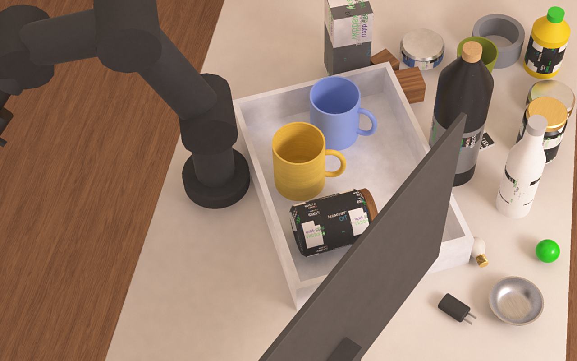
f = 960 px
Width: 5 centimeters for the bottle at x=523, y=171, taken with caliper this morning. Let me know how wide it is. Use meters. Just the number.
0.05

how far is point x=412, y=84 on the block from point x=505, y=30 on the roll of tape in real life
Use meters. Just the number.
0.22

